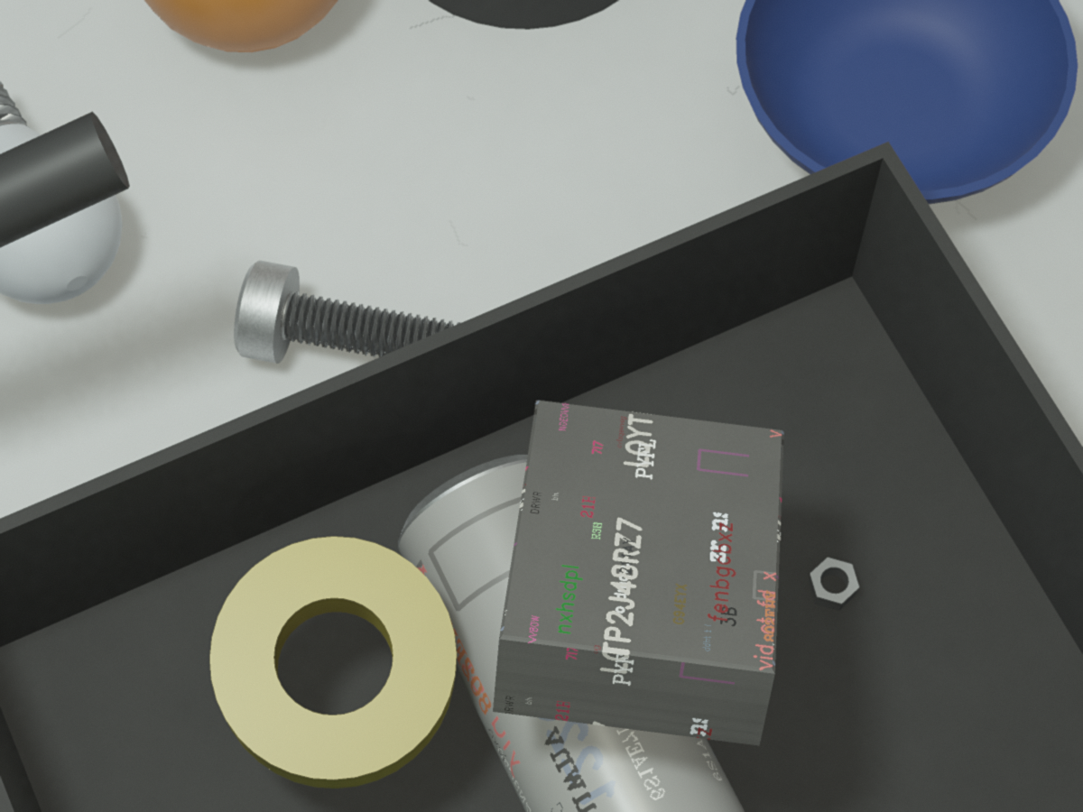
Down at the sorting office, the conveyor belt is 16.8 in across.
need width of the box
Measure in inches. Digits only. 2.6
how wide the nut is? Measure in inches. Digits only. 0.6
